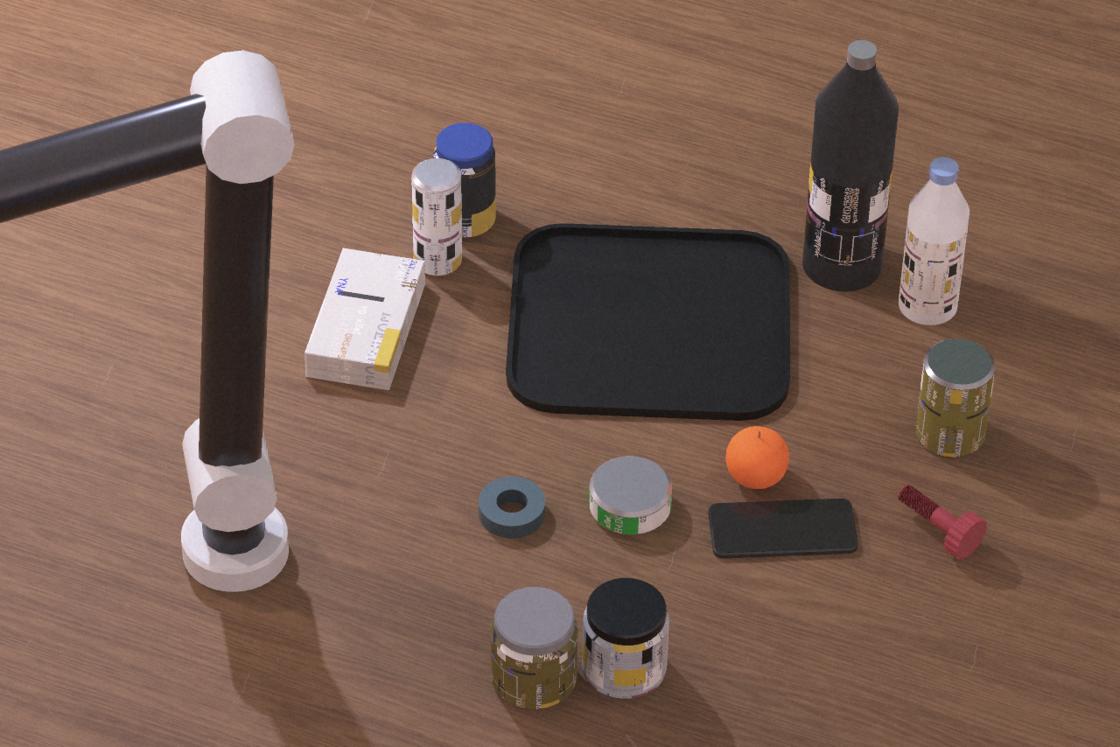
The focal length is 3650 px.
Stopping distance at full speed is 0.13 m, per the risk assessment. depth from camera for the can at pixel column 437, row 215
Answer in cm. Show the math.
Real size ≈ 5.2 cm
Endpoints: (413, 217), (461, 216)
Apparent size = √((461 − 413)² + (217 − 216)²) = 48 px
Depth = focal length × real size / apparent size = 3650 × 5.2 / 48 = 395.4 cm
